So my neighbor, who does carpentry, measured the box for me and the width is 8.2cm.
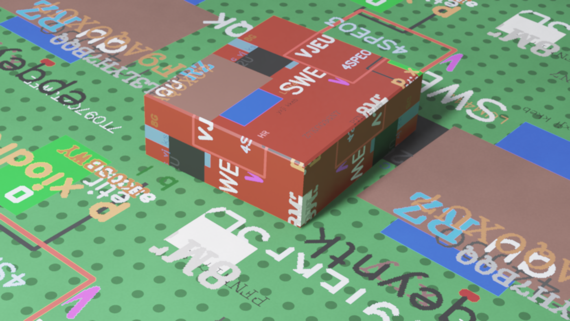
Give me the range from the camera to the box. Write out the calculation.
Physical size = 8.2 cm (your figure)
Edge pixels: (188, 67), (380, 159)
Size in the image = sqrt((380 - 188)**2 + (159 - 67)**2) = 213 px
Focal length ~ 1150 px
Depth = focal length * physical size / size in the image = 1150 * 8.2 / 213 = 44.3 cm
